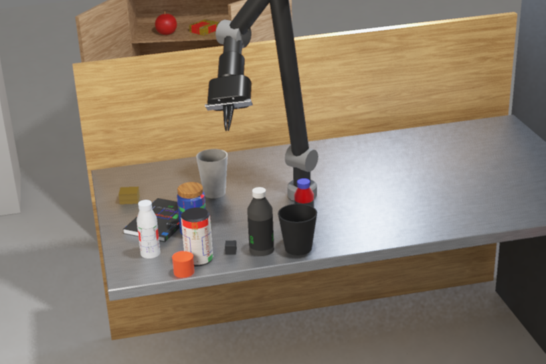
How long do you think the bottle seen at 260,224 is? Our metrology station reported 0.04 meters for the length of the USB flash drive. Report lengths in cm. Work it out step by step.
Distance ≈ 220.8 cm
Edge pixels: (258, 187), (261, 255)
Apparent size = √((261 - 258)² + (255 - 187)²) = 68 px
Focal length ≈ 960 px
Physical size = distance · apparent size / focal length = 220.8 · 68 / 960 = 15.6 cm
